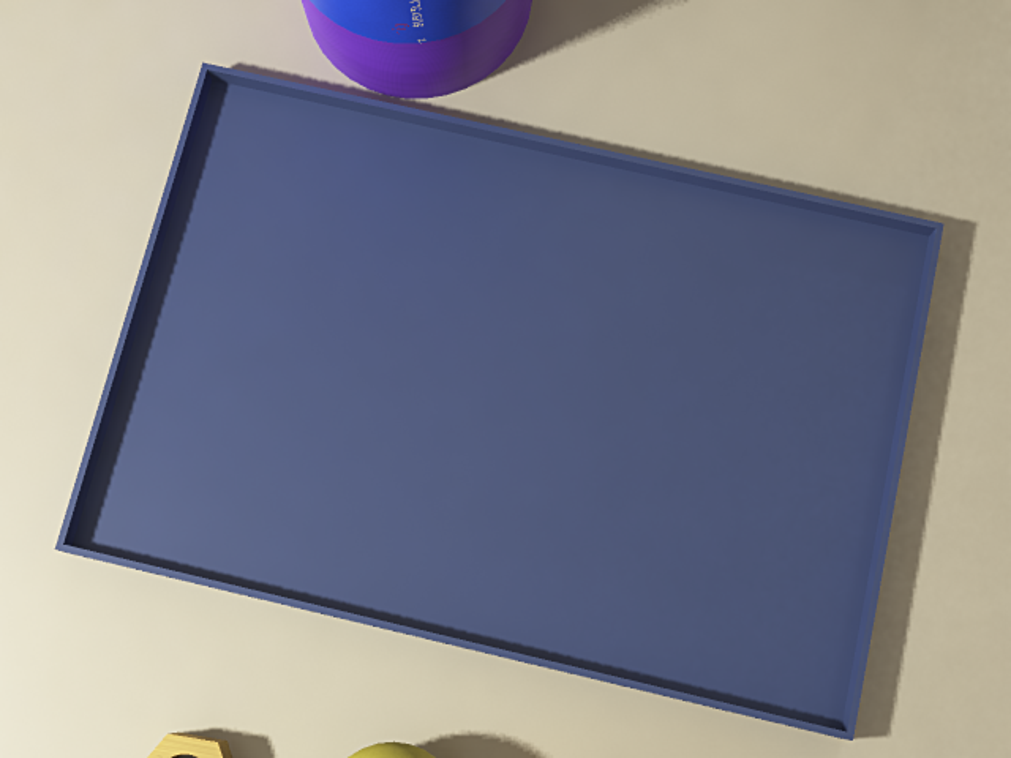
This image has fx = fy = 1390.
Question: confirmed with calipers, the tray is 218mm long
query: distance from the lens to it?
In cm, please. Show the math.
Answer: Real span = 21.8 cm (your figure)
Edges: (129, 301), (898, 482)
Span in pixels = √((898 − 129)² + (482 − 301)²) = 790 px
Distance = focal length × real span ÷ span in pixels = 1390 × 21.8 ÷ 790 = 38.4 cm
